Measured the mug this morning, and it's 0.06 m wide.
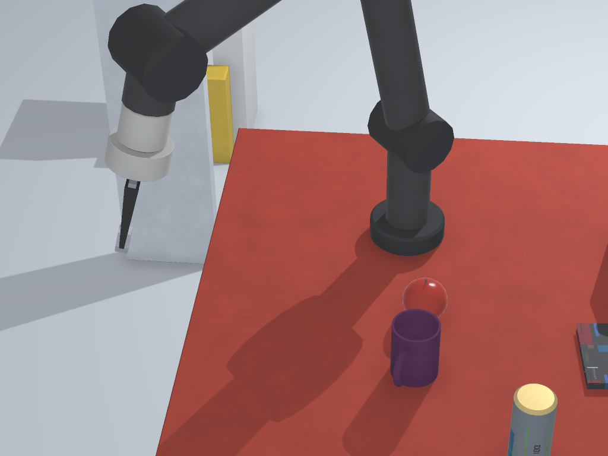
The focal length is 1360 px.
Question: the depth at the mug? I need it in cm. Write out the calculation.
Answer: Real size = 6.0 cm (your figure)
Edges: (391, 347), (439, 348)
Size in the image = √((439 - 391)² + (348 - 347)²) = 48 px
Depth = focal length · real size / size in the image = 1360 · 6.0 / 48 = 170.0 cm
